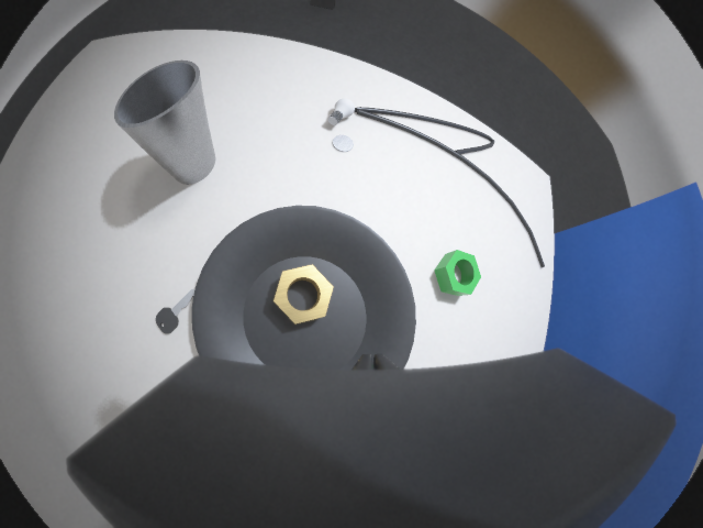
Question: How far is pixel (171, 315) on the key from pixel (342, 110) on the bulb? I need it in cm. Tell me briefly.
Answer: Around 25 centimetres.

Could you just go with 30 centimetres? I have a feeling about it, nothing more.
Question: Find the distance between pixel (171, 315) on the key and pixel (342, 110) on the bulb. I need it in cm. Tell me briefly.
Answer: Looks like 25 centimetres.

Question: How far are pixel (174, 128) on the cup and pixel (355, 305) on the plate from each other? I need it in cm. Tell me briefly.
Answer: Straight line: 19 centimetres.

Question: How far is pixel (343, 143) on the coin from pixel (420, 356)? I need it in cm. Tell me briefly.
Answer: Around 22 centimetres.

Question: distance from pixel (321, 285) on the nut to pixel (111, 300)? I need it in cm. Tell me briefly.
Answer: About 20 centimetres apart.

